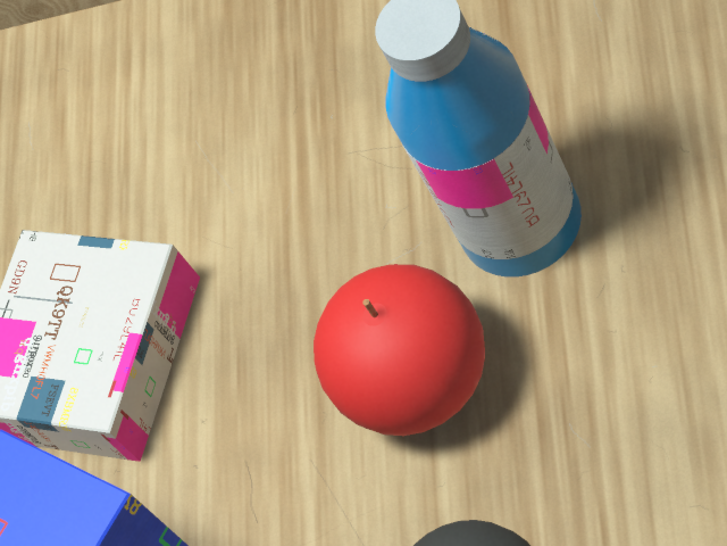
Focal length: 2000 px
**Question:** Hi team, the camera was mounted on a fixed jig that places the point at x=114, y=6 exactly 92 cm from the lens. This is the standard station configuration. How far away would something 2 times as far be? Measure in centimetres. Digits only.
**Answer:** 184

